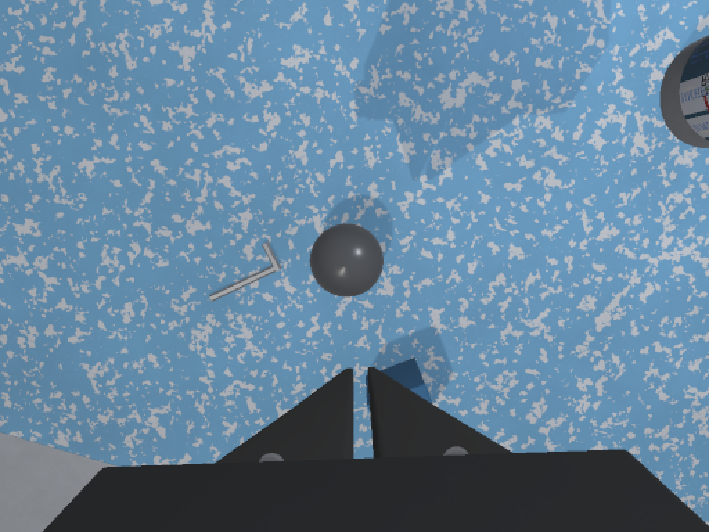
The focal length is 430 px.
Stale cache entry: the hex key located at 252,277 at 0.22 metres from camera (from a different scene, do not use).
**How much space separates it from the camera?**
0.252 metres

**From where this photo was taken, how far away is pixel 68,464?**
1.189 metres

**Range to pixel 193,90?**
0.24 metres

